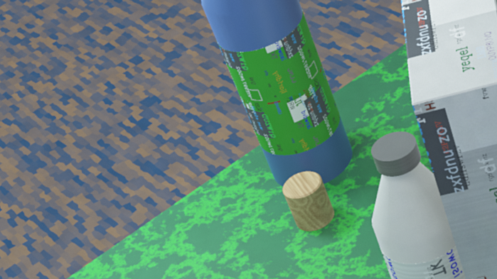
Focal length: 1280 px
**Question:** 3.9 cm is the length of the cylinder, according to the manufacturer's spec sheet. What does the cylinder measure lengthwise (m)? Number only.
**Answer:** 0.039

